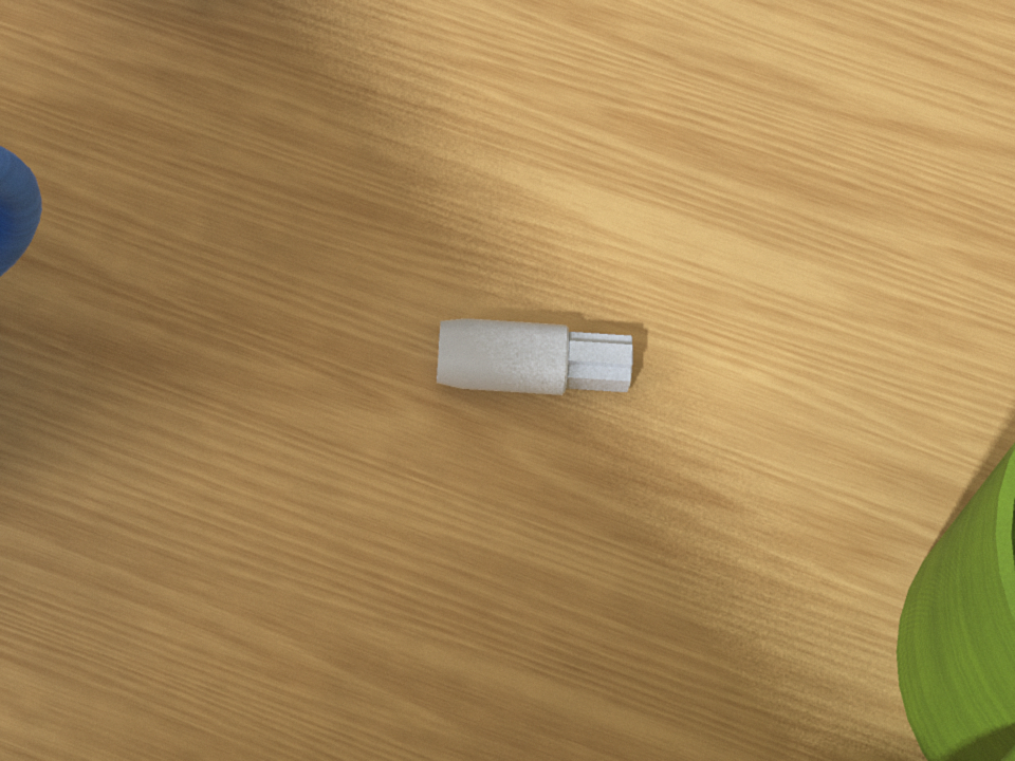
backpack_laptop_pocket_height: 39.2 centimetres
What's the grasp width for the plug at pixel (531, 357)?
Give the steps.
Distance from the camera ≈ 48.8 cm
Opposite edges: (533, 392), (537, 323)
Apparent size = √((537 - 533)² + (392 - 323)²) = 69 px
Focal length ≈ 2100 px
True size = distance from the camera · apparent size / focal length = 48.8 · 69 / 2100 = 1.6 cm
